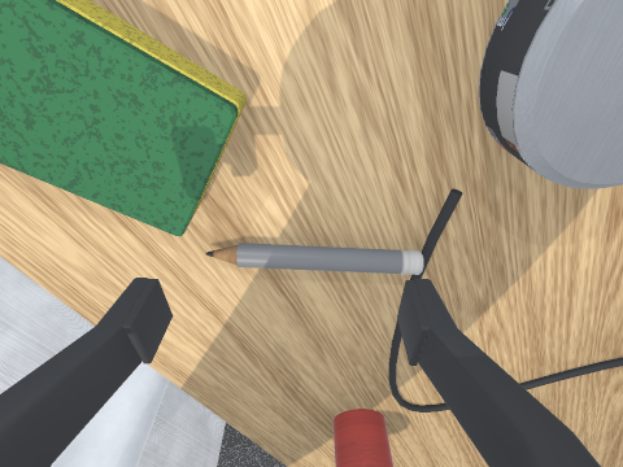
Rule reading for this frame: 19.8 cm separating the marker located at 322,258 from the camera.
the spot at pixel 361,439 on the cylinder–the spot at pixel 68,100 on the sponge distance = 35.6 cm
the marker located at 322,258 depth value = 19.8 cm
